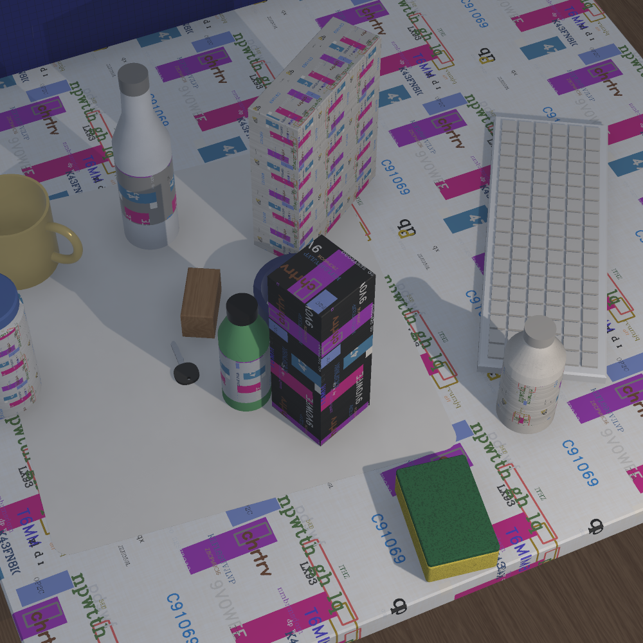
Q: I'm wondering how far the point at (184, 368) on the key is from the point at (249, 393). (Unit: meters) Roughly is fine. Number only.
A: 0.1
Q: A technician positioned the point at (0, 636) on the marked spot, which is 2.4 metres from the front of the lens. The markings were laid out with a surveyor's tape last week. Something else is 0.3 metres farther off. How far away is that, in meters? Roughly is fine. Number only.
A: 2.7
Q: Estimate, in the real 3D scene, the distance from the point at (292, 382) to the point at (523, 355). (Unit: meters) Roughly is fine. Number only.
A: 0.2
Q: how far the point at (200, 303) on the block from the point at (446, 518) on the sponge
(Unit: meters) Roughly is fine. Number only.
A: 0.3
